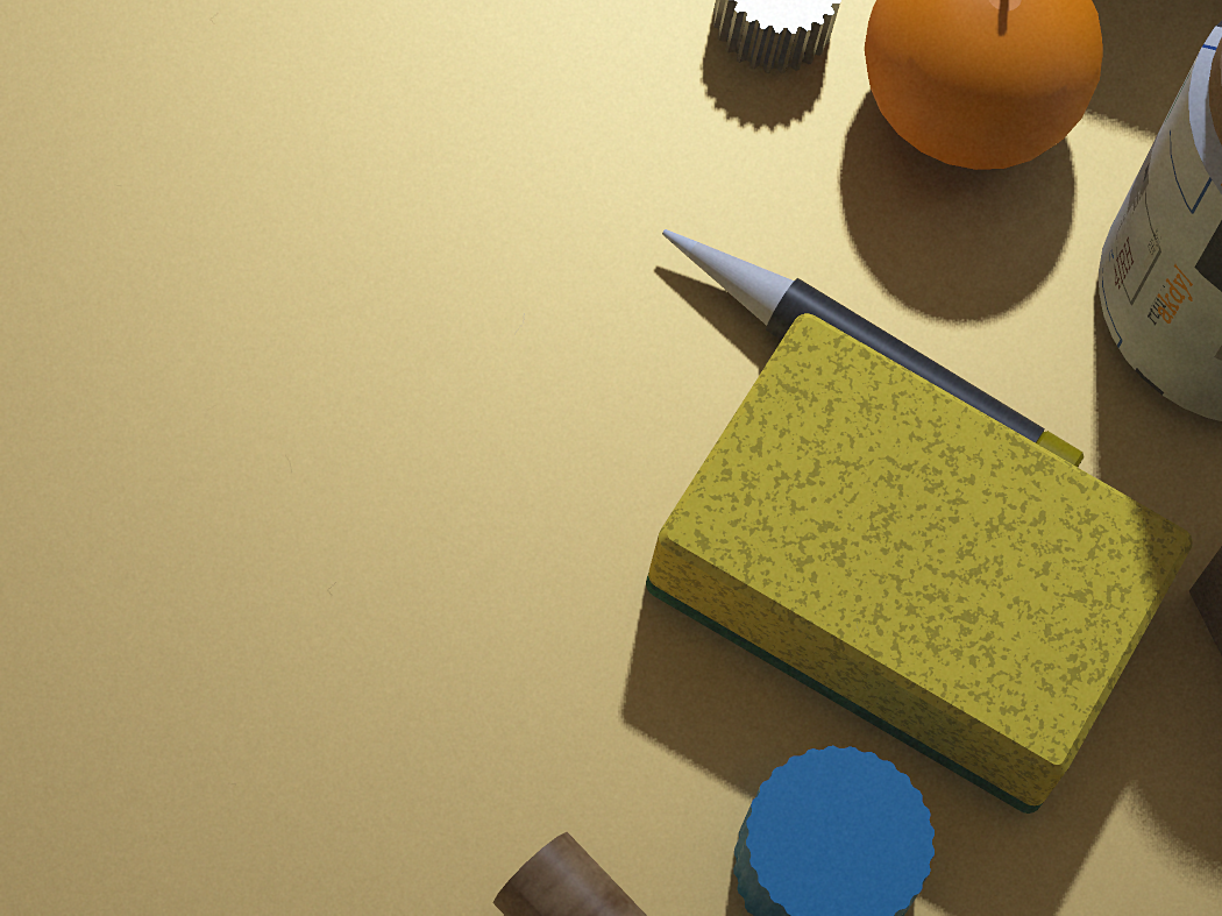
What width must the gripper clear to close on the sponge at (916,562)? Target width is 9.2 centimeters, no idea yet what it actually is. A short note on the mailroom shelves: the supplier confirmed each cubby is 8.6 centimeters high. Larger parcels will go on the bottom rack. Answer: 8.1 centimeters
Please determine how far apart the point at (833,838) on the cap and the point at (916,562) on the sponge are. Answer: 7.1 centimeters
